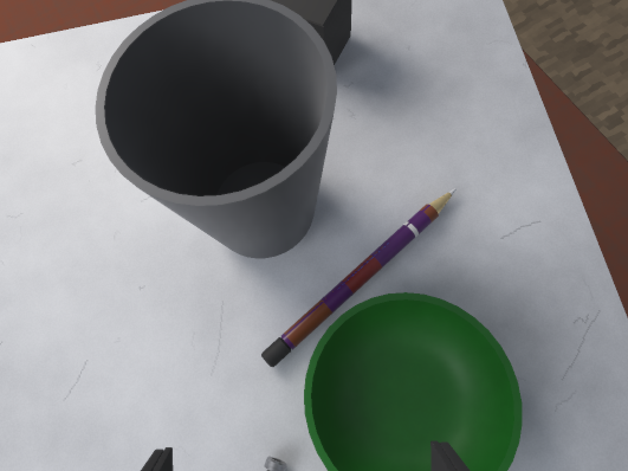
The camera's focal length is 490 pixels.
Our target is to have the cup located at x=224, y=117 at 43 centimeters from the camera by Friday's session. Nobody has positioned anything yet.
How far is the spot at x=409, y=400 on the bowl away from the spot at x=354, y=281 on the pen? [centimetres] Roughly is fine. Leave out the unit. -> 6
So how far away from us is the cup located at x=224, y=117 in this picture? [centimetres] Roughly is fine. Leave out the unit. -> 22
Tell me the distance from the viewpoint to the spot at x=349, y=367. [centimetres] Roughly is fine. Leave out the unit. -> 22
